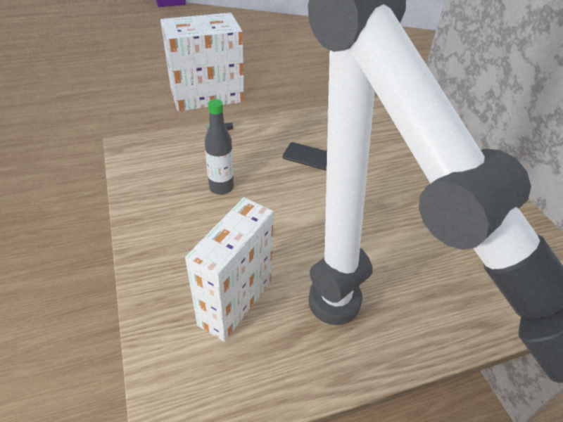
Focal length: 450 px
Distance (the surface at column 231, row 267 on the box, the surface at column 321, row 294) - 19.3 centimetres
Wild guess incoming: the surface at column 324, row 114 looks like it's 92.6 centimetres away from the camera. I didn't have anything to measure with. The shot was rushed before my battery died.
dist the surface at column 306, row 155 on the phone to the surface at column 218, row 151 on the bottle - 28.1 centimetres
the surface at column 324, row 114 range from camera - 132.5 centimetres
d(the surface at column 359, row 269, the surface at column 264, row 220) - 18.6 centimetres
